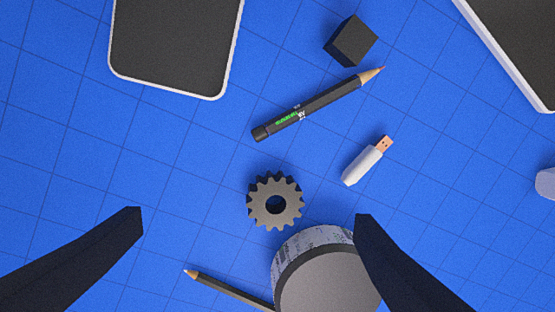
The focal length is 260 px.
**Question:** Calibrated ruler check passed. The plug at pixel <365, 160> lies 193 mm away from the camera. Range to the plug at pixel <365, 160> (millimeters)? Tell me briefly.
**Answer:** The distance from the camera to the plug at pixel <365, 160> is 193 mm.

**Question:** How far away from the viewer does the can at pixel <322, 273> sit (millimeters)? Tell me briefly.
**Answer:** The range from the camera to the can at pixel <322, 273> is 186 mm.

